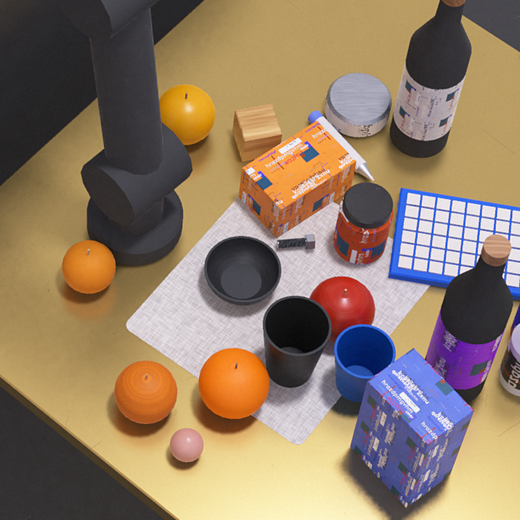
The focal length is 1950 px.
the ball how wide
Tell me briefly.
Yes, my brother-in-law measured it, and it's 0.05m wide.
0.05m

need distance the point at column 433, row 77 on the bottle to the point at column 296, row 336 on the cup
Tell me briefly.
It comes to 0.46m.

